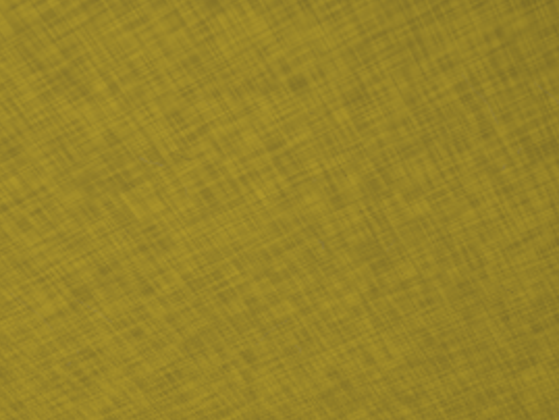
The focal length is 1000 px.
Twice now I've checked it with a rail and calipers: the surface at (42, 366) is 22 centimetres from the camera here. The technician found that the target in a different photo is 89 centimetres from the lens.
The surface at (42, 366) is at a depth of 22 centimetres.
